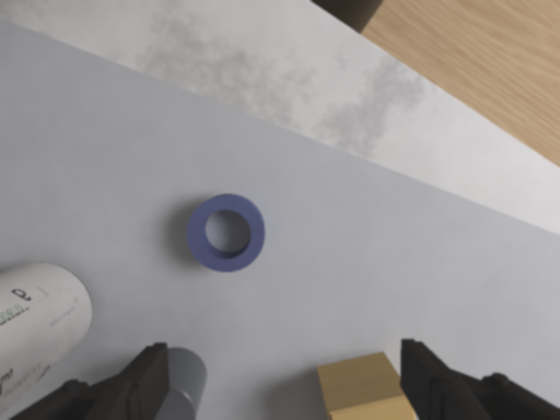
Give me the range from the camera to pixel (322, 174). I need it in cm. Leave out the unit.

23.3

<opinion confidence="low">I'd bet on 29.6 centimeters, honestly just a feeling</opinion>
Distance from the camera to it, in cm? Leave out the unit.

23.3

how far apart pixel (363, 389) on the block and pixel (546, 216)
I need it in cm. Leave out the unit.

17.8

